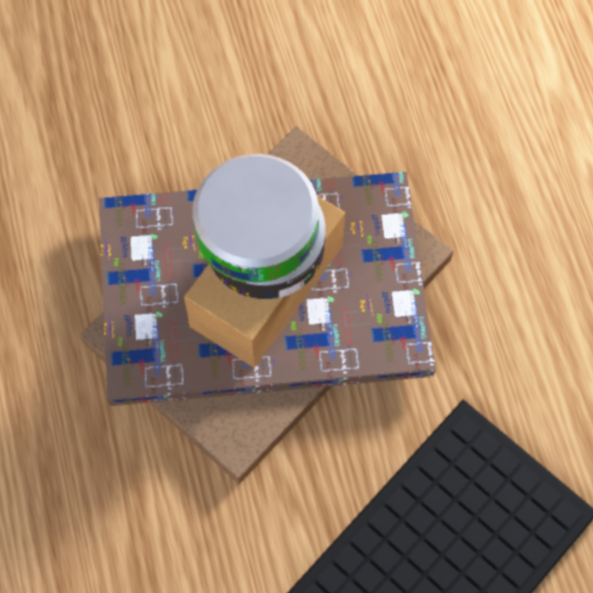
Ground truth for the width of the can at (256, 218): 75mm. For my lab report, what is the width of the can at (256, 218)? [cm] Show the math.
Actual span ≈ 7.5 cm (from the question)
There's nothing to calculate: the width is 7.5 cm.
